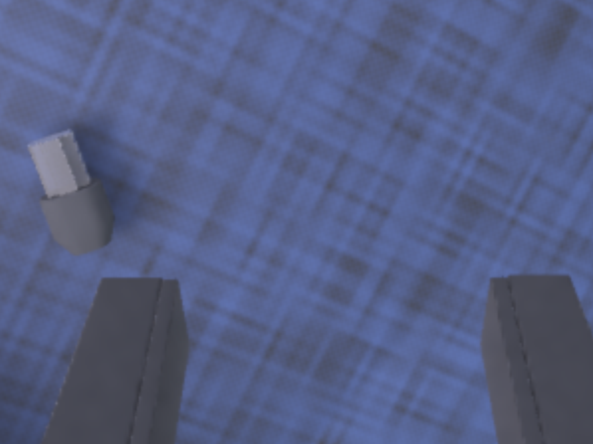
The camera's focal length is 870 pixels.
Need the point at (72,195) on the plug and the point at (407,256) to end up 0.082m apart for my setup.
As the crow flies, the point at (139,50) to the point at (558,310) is 0.163m.
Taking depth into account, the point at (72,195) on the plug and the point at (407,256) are 0.105m apart.
